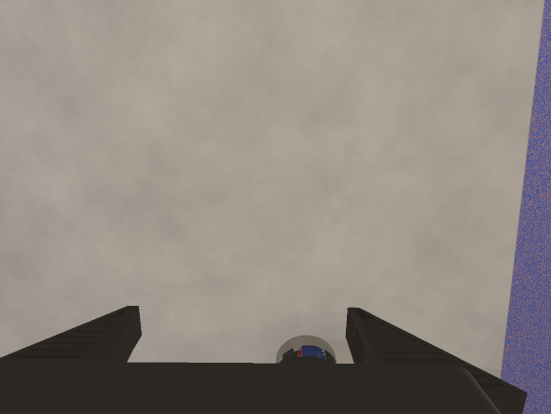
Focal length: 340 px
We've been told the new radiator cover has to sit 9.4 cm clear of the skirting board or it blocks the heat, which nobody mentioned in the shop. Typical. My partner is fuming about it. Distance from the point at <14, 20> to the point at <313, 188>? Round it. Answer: Approx. 27 cm.
